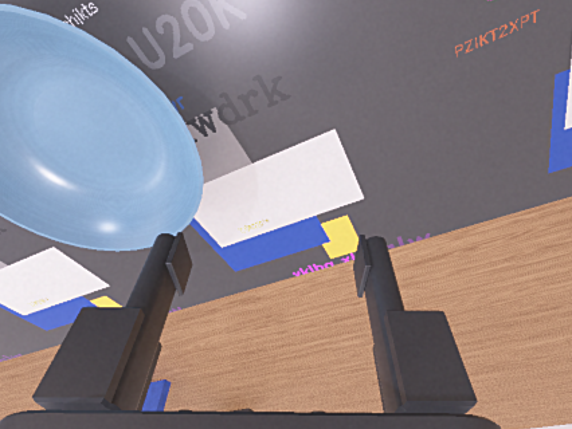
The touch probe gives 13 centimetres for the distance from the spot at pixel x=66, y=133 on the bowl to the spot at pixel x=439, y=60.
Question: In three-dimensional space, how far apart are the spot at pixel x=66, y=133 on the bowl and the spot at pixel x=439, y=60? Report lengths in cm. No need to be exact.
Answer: 13 centimetres

